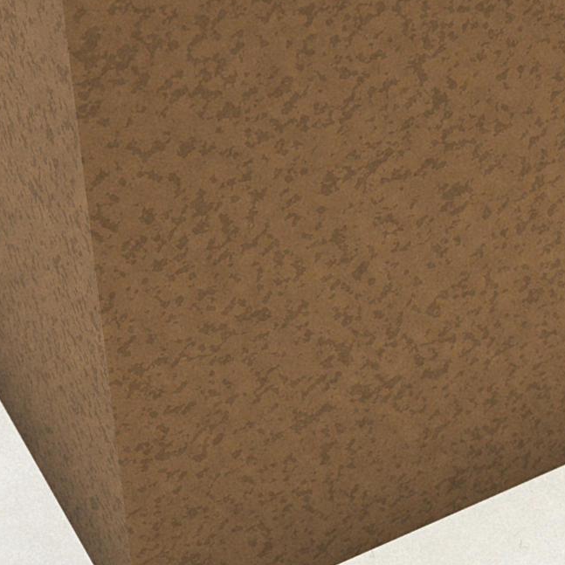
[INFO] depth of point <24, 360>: 35.5 centimetres
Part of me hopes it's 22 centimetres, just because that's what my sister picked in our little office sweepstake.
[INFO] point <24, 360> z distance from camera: 35.5 centimetres
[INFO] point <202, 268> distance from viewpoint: 28.5 centimetres
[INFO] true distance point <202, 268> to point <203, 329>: 1.4 centimetres
